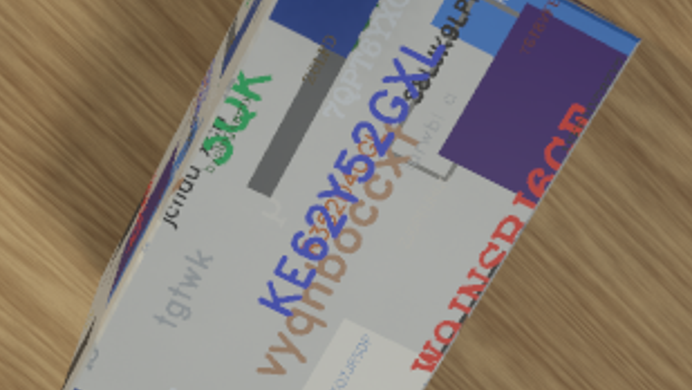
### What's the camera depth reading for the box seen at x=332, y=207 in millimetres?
214 mm

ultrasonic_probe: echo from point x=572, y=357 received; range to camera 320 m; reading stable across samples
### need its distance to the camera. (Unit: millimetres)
320 m can't be right. It looks like about 319 mm.

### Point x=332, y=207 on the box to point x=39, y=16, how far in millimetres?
109 mm

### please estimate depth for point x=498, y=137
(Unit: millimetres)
211 mm

